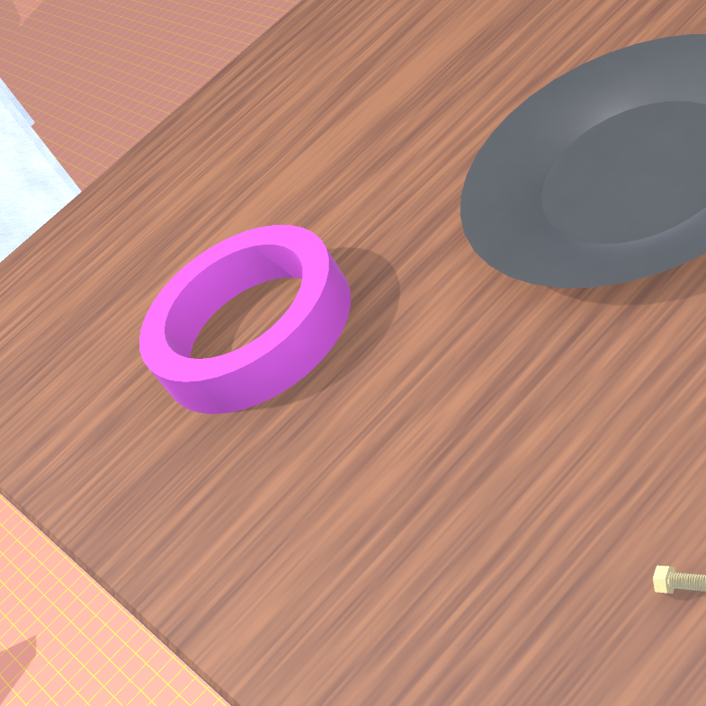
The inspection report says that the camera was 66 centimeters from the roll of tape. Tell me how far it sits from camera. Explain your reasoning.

Depth = 66.0 cm (your figure)
So the depth is 66.0 cm.
